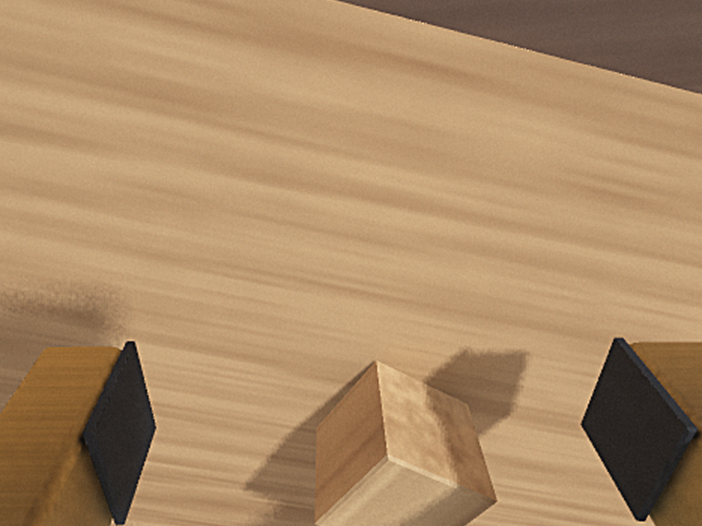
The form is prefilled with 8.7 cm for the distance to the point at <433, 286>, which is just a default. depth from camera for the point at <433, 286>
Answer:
approximately 10.6 cm
